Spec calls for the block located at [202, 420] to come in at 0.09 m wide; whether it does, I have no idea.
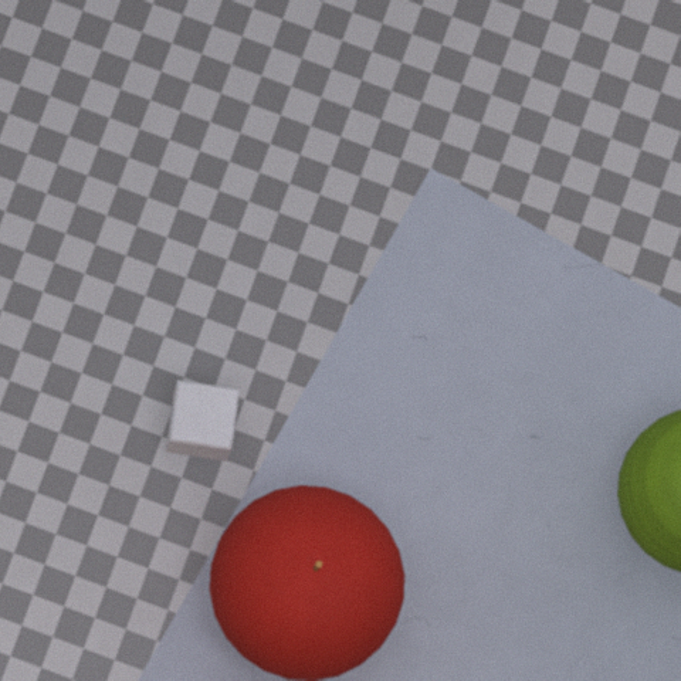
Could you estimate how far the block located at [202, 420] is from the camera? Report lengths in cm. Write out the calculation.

Real size ≈ 2.6 cm
Opposite edges: (170, 416), (235, 425)
Apparent size = √((235 − 170)² + (425 − 416)²) = 66 px
Focal length ≈ 3710 px
Depth = focal length × real size ÷ apparent size = 3710 × 2.6 ÷ 66 = 146.2 cm
